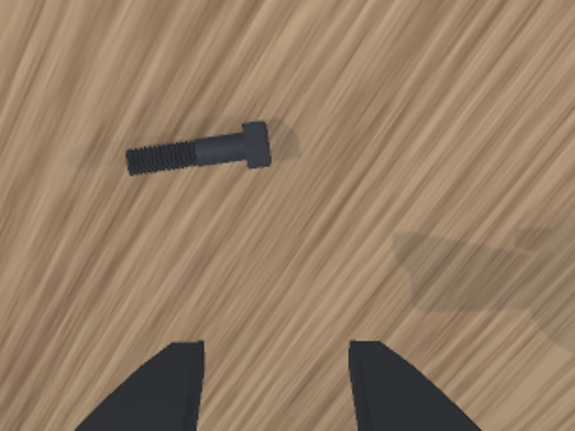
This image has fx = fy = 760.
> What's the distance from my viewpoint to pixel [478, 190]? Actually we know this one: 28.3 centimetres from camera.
28.3 centimetres
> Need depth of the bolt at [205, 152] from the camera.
24.6 centimetres
